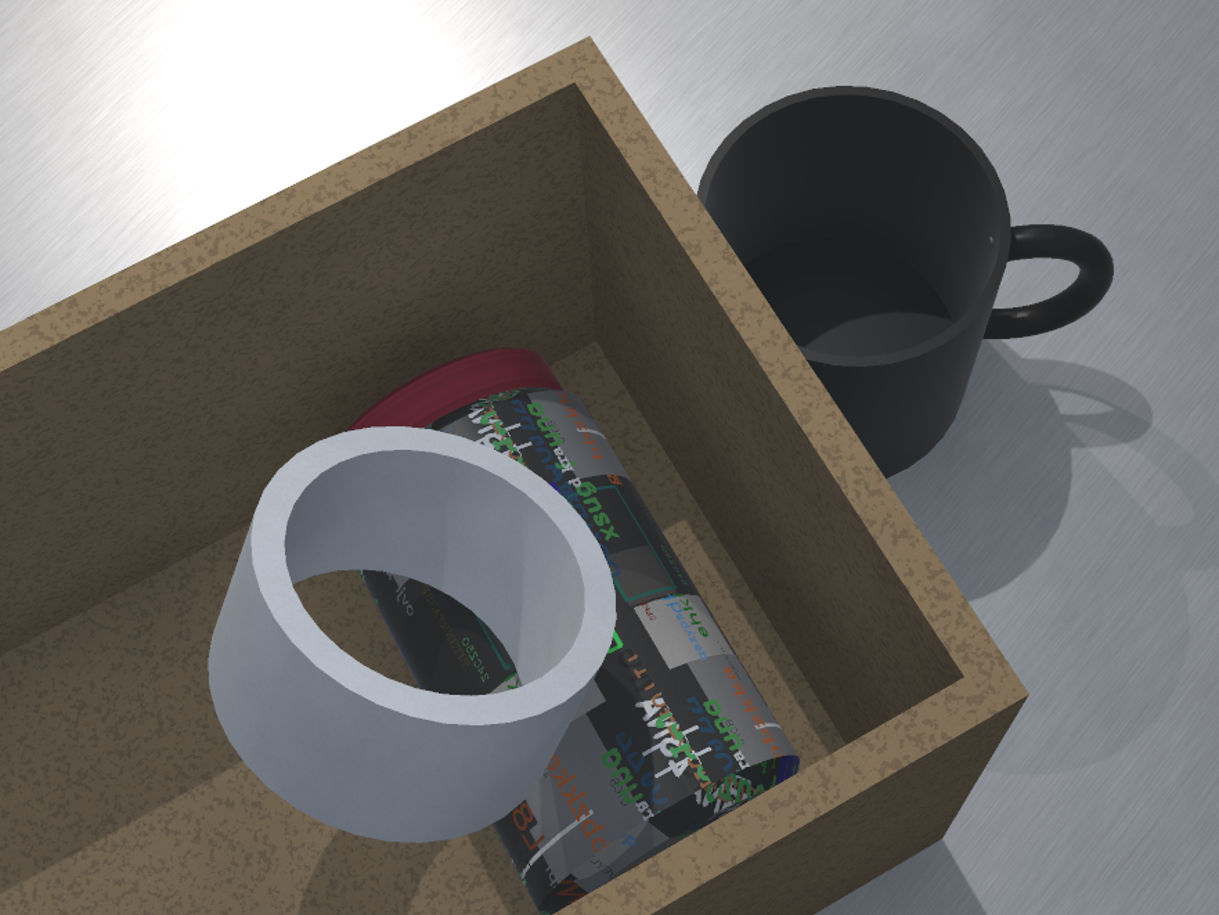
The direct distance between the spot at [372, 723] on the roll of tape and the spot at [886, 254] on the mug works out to 0.291 metres.
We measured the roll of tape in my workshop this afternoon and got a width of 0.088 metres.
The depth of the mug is 0.702 metres.
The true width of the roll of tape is 0.088 metres.
